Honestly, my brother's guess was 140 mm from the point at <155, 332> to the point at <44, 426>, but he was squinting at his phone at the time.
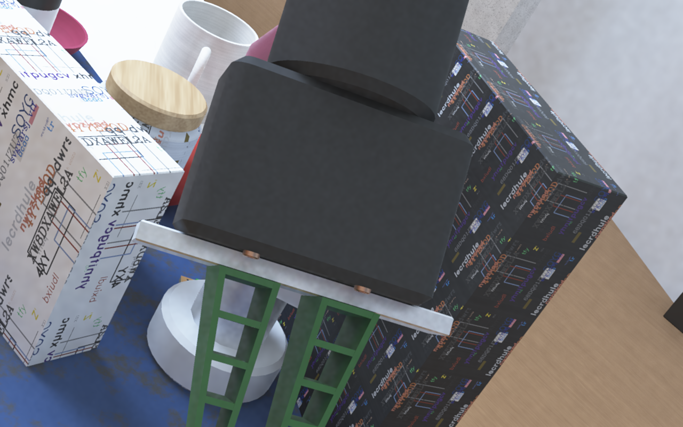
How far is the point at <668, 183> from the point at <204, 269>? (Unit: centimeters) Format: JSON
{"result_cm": 332.2}
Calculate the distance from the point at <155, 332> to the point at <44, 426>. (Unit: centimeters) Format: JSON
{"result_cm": 11.7}
